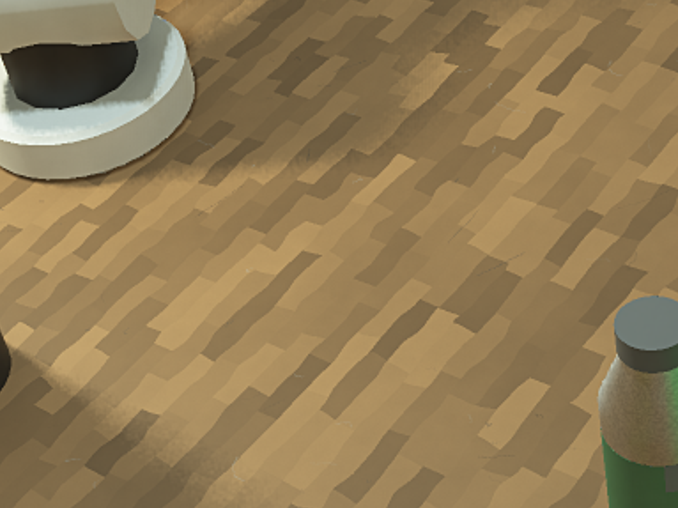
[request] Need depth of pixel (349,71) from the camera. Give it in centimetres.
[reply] It's about 108.7 centimeters away.
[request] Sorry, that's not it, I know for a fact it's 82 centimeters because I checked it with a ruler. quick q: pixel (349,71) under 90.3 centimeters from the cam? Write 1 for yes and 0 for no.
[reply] 1
